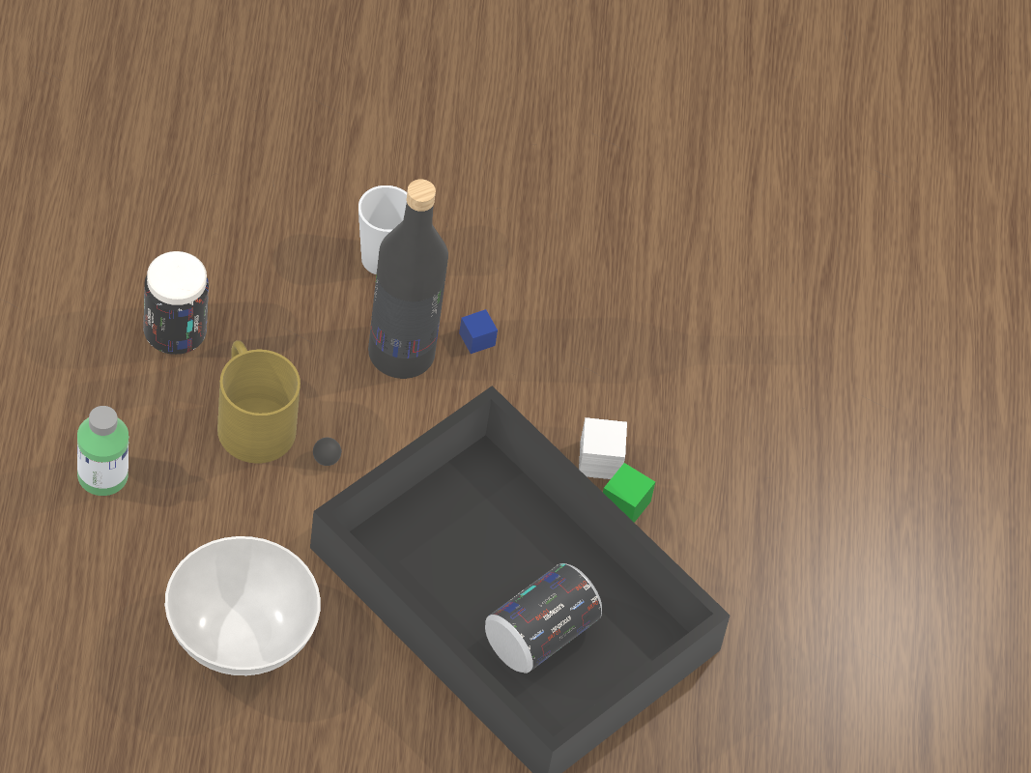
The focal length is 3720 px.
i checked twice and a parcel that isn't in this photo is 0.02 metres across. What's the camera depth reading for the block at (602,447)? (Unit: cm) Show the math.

Physical size ≈ 4.9 cm
Opposite edges: (580, 446), (624, 451)
Size in the image = √((624 − 580)² + (451 − 446)²) = 44 px
Distance = focal length × physical size ÷ size in the image = 3720 × 4.9 ÷ 44 = 414.3 cm
